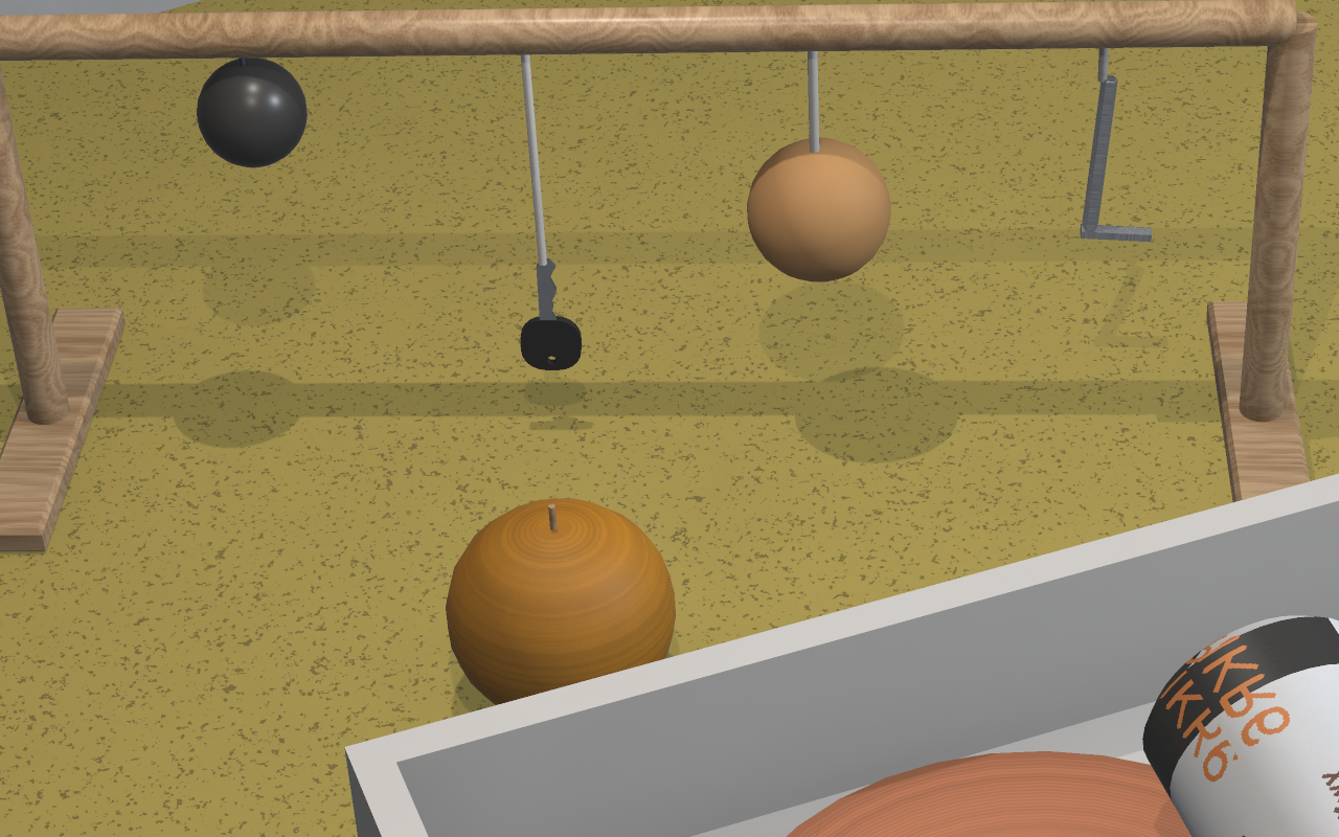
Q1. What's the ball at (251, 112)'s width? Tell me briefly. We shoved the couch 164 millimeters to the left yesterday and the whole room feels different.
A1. It measures about 42 millimeters.

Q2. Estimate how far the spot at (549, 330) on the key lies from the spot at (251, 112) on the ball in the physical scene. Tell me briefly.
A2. It comes to 157 millimeters.

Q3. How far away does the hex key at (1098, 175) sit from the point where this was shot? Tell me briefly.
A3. Depth: 1190 millimeters.

